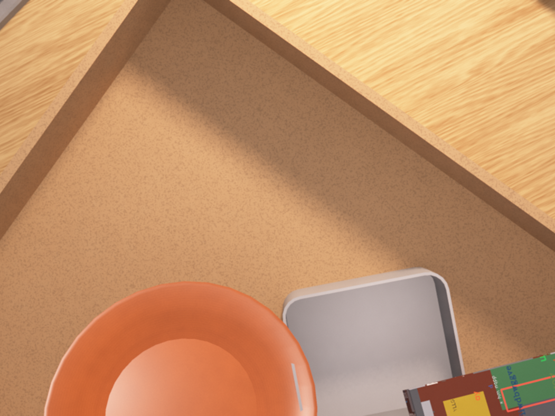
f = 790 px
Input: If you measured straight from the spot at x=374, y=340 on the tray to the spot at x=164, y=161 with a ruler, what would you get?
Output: The distance is about 21.7 cm.
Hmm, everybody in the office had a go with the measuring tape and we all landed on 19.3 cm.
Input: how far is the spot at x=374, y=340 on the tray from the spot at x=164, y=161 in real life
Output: 19.3 cm
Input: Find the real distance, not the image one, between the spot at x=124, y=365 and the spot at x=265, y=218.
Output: Straight line: 14 cm.
